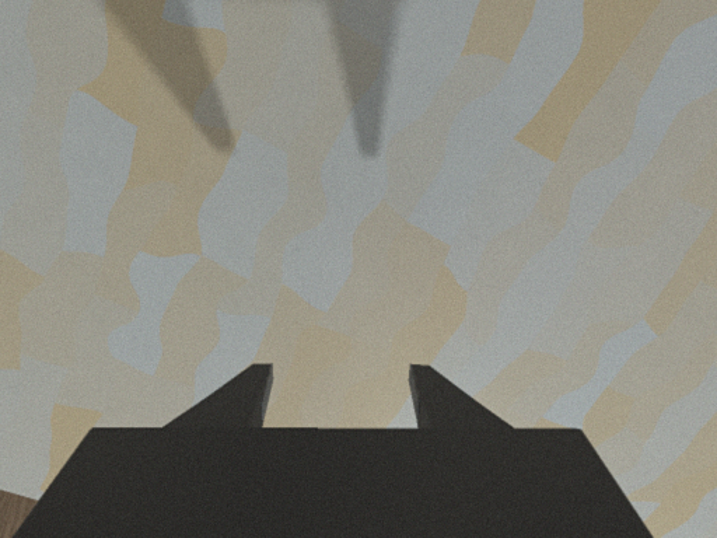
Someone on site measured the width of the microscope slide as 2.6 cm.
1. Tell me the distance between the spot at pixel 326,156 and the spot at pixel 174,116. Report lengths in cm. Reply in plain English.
I'd say 6.3 cm.
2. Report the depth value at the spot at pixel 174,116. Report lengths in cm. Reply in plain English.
About 18.6 cm.
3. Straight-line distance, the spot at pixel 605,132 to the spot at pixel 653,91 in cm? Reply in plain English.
The distance is about 2.2 cm.
